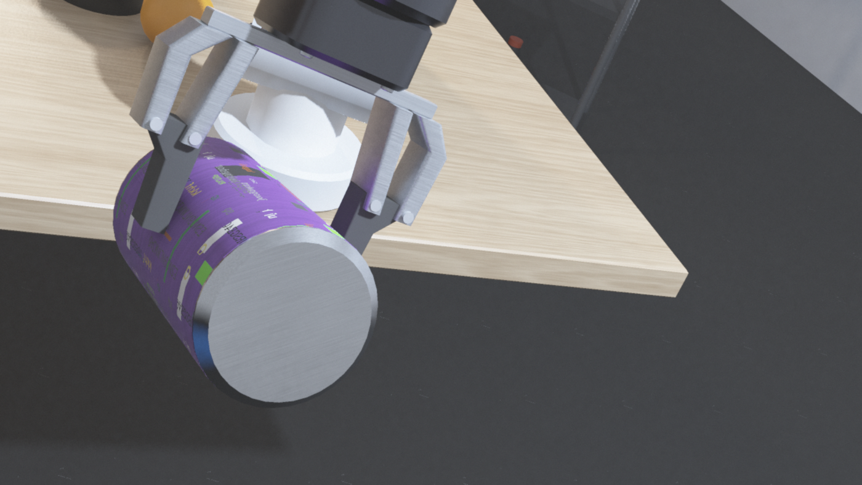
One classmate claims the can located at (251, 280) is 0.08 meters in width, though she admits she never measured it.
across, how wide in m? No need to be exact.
0.06 meters.
